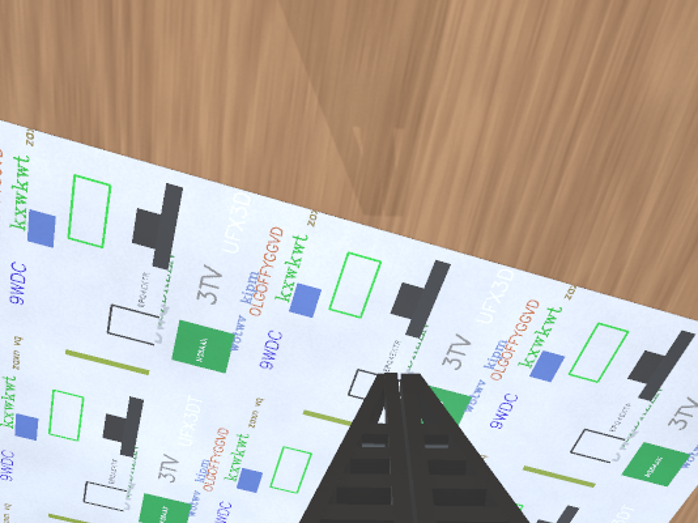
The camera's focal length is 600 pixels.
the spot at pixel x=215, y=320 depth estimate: 17.5 cm
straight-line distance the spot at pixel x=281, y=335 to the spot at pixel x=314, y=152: 5.6 cm
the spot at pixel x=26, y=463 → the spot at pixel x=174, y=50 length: 14.9 cm
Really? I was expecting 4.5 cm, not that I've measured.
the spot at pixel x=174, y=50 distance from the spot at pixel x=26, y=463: 14.9 cm
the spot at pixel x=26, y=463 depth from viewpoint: 20.5 cm
